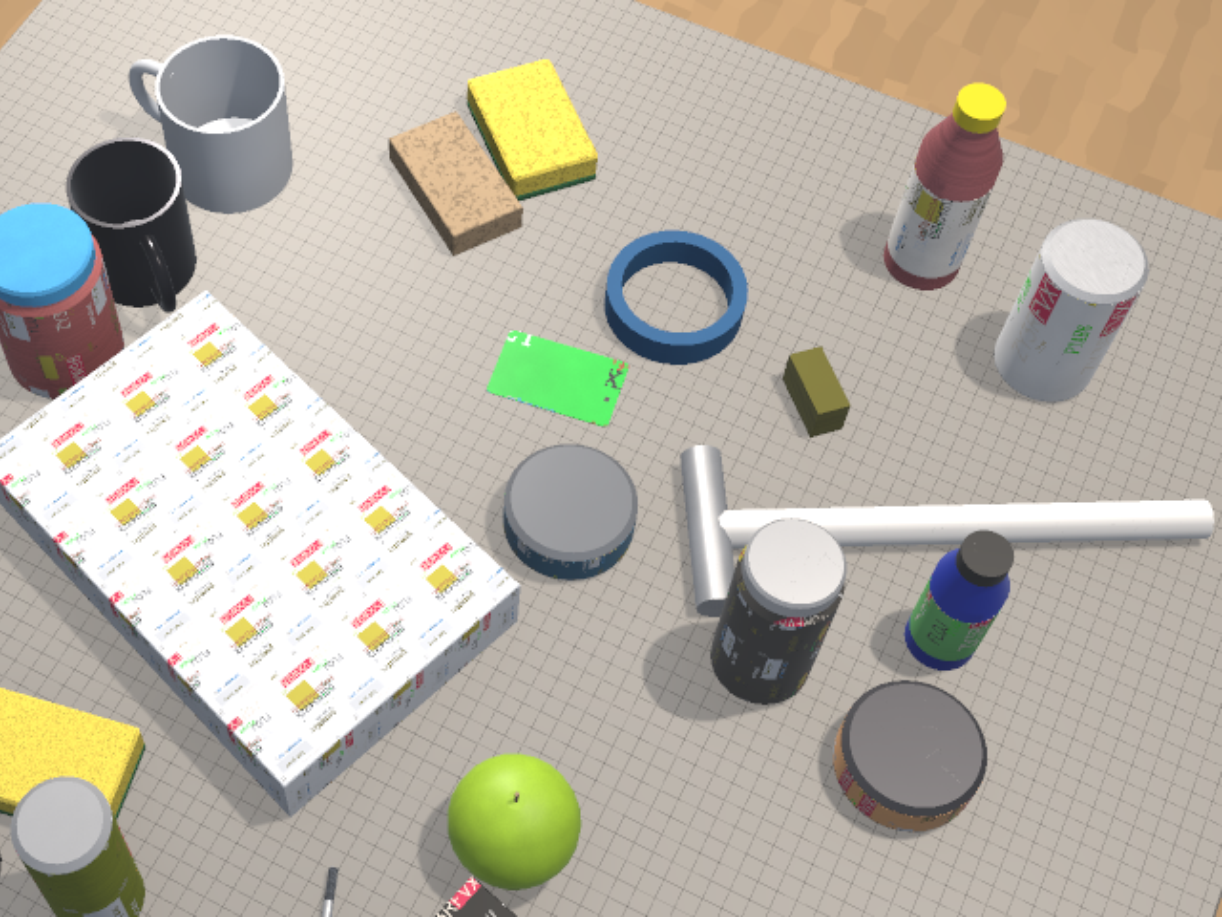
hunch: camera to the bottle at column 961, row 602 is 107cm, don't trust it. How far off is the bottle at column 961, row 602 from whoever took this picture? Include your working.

True size ≈ 4.3 cm
Edge pixels: (928, 580), (995, 618)
Apparent size = √((995 - 928)² + (618 - 580)²) = 77 px
Focal length ≈ 1840 px
Depth = focal length · true size / apparent size = 1840 · 4.3 / 77 = 102.8 cm
